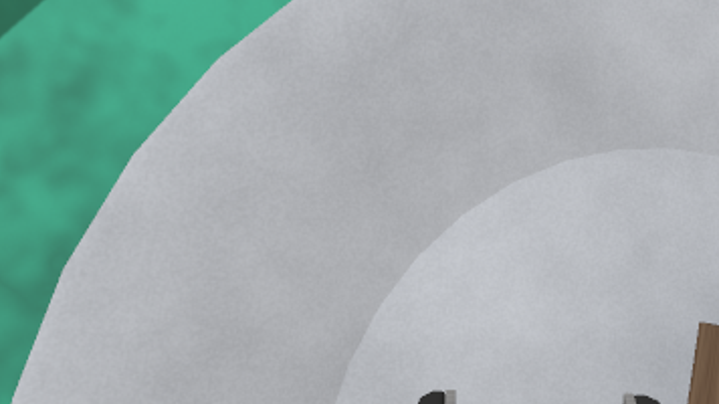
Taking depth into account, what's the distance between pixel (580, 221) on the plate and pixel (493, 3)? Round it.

roughly 5 cm

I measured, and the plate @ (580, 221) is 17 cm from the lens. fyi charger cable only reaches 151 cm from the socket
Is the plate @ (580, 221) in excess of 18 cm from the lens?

no

